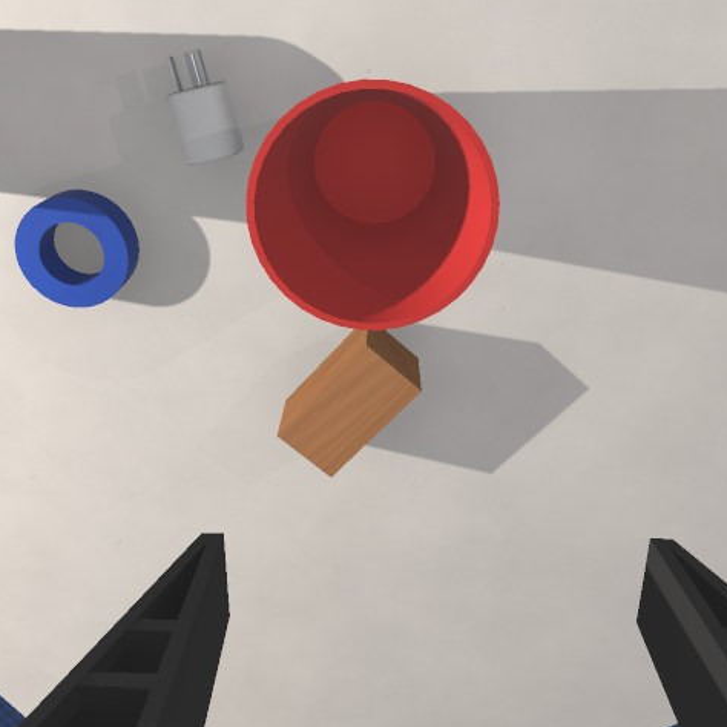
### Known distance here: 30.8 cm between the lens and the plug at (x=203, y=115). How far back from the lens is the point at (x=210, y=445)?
Depth: 40.3 cm.

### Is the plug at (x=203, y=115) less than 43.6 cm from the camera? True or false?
True.

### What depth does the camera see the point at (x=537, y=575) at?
It's 43.2 cm away.

